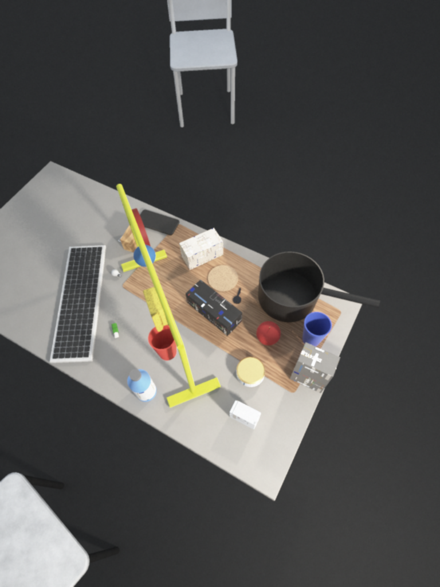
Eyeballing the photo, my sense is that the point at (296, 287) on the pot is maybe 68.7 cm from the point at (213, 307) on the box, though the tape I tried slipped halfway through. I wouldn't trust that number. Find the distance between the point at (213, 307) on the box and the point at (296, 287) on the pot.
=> 30.2 cm
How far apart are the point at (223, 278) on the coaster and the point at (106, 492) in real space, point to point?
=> 118.4 cm
